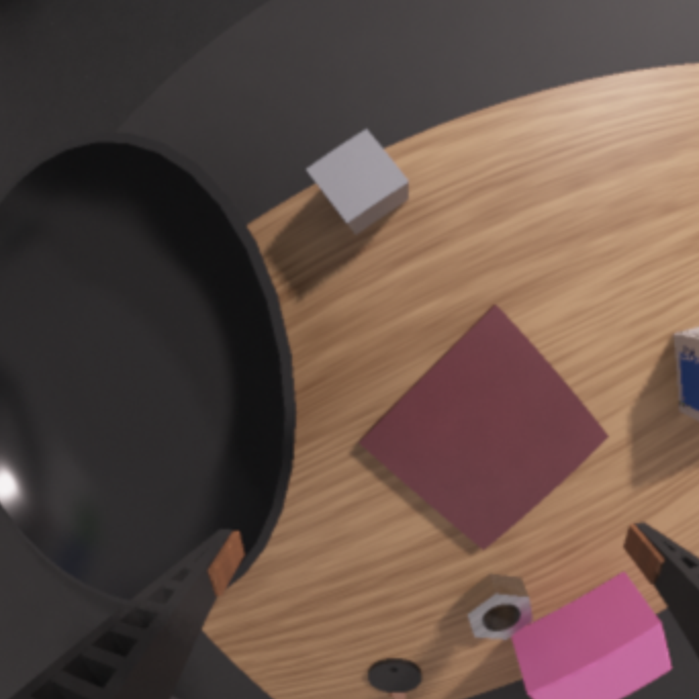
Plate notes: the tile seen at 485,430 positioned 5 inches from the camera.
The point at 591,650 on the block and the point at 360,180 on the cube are 7.4 inches apart.
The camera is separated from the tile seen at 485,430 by 5 inches.
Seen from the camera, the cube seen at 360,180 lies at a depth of 4.2 inches.
